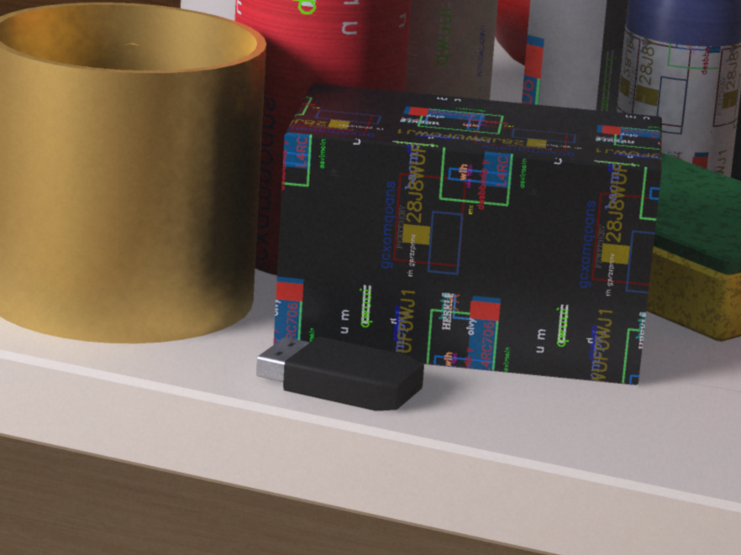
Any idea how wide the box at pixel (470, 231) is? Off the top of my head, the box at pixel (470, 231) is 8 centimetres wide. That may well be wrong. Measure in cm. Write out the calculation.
Depth ≈ 80.6 cm
Edges: (281, 214), (652, 251)
Span in the image = √((652 − 281)² + (251 − 214)²) = 373 px
Focal length ≈ 2510 px
True span = depth × span in the image ÷ focal length = 80.6 × 373 ÷ 2510 = 12.0 cm
